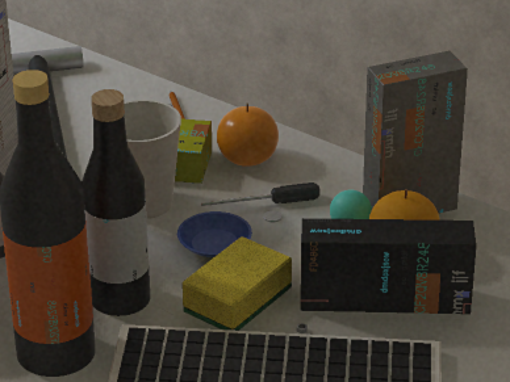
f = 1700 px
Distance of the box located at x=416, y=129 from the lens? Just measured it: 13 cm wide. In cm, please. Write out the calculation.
Actual size ~ 13.0 cm, as given
Edges: (366, 129), (462, 133)
Size in pixels = sqrt((462 - 366)**2 + (133 - 129)**2) = 96 px
Distance from the camera = focal length * actual size / size in pixels = 1700 * 13.0 / 96 = 230.2 cm
